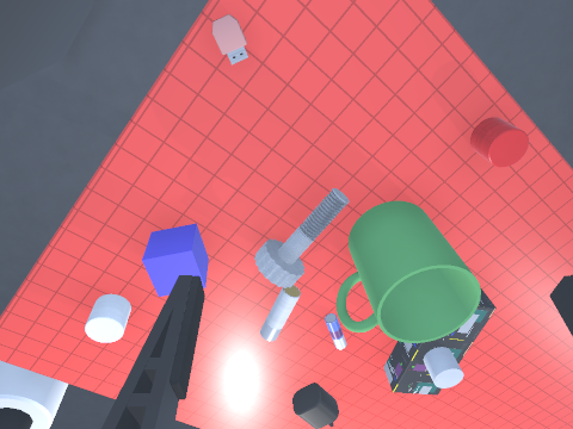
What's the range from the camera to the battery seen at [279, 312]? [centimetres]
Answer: 42.7 cm.
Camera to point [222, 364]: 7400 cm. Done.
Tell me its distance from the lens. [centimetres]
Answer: It looks closer to 49 cm, so I'd double-check that 7400 cm.
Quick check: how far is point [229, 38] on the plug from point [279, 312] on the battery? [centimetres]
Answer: 27.4 cm.
